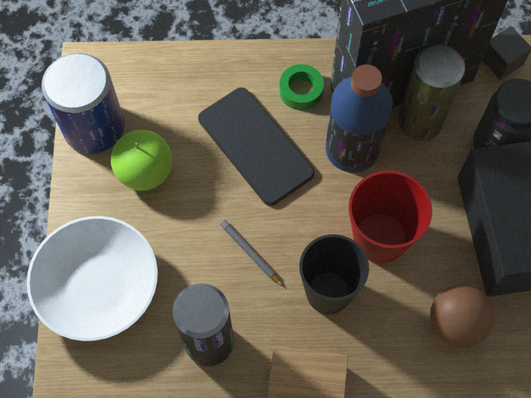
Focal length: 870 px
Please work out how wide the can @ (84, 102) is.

71 mm

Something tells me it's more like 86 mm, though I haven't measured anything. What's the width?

71 mm

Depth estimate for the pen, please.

967 mm

